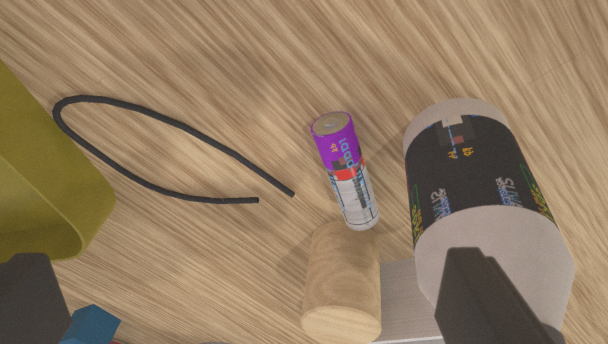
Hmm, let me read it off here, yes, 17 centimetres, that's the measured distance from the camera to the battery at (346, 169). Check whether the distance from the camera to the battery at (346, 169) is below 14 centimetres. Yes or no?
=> no
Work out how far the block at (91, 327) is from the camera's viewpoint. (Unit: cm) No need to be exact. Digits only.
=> 32
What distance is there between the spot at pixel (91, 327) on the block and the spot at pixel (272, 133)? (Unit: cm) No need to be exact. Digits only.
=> 26
